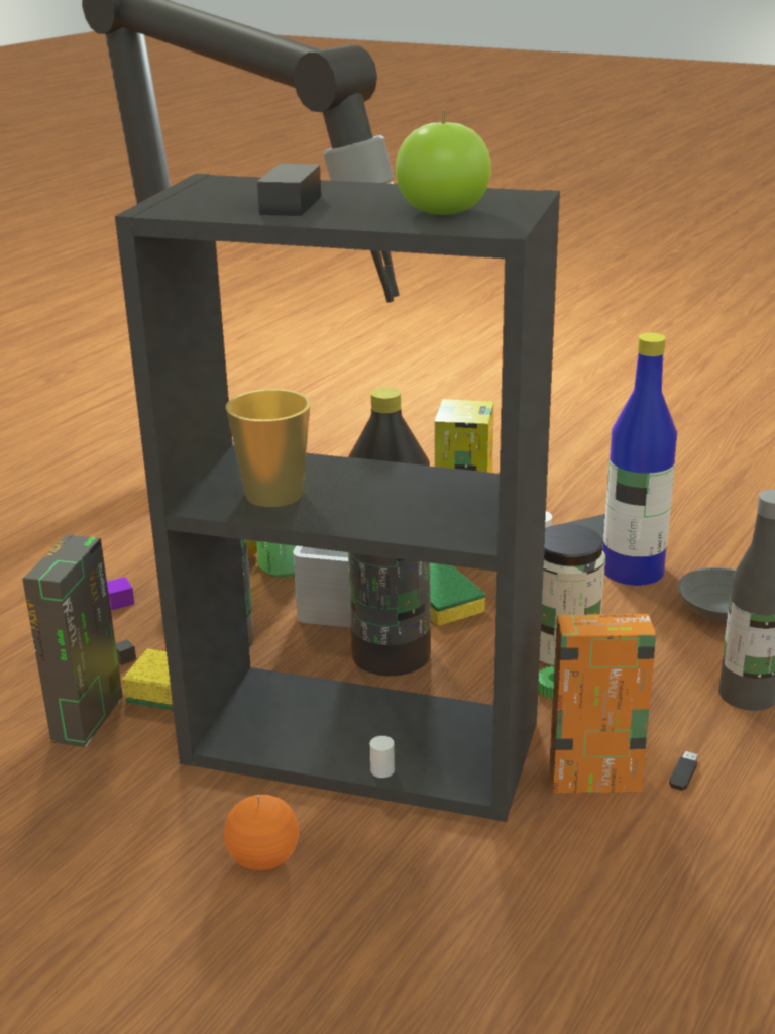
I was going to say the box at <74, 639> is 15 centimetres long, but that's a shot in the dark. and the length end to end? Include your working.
Depth ≈ 125.4 cm
Edges: (59, 542), (87, 743)
Size in the image = √((87 - 59)² + (743 - 542)²) = 203 px
Focal length ≈ 1270 px
Actual size = depth × size in the image / focal length = 125.4 × 203 / 1270 = 20.0 cm
